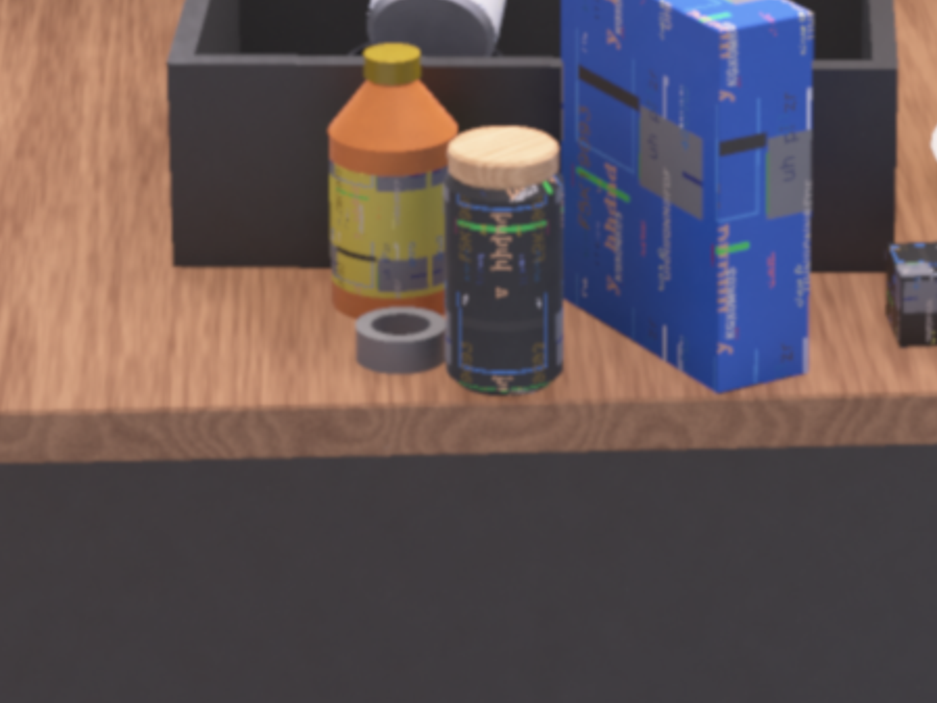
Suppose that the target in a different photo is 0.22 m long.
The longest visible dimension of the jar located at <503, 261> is 0.14 m.
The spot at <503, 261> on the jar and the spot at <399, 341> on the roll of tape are 0.09 m apart.
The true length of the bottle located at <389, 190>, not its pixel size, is 0.14 m.
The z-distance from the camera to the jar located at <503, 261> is 2.96 m.
